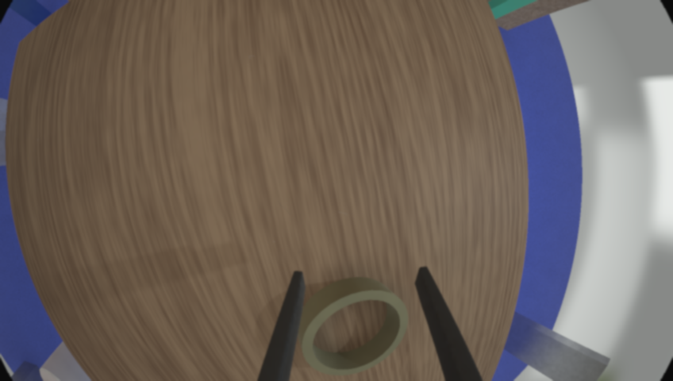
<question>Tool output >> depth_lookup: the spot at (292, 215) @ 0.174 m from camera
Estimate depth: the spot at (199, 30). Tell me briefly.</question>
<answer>The camera is 0.135 m from the spot at (199, 30).</answer>
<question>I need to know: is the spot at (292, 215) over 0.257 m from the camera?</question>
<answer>No</answer>
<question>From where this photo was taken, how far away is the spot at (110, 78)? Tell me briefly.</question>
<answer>The camera is 0.113 m from the spot at (110, 78).</answer>
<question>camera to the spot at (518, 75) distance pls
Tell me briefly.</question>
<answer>That's 1.581 m.</answer>
